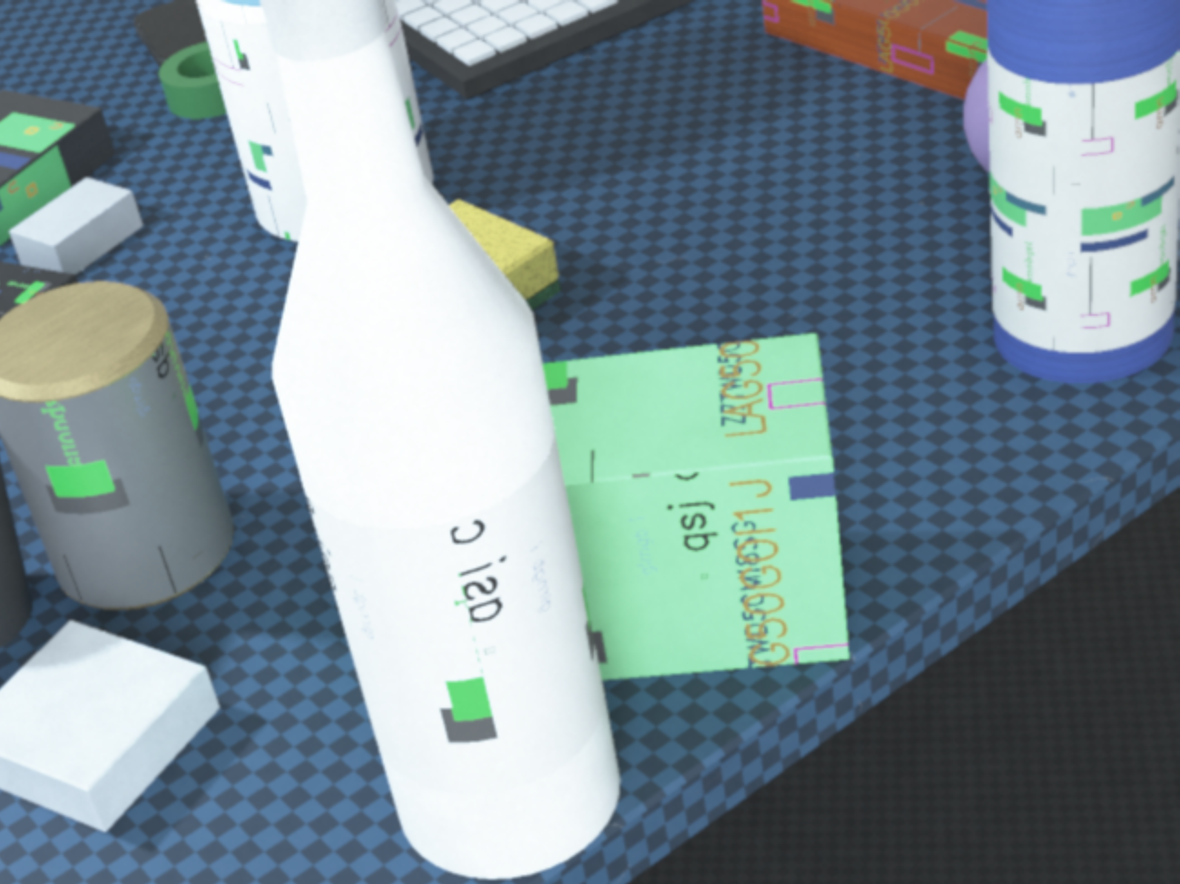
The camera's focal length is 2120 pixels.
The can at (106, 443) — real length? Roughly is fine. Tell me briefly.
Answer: It comes to about 13cm.
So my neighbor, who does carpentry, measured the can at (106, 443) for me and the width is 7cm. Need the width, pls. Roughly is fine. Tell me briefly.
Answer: 7cm
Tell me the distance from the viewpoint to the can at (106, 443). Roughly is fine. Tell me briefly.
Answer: That's 76cm.
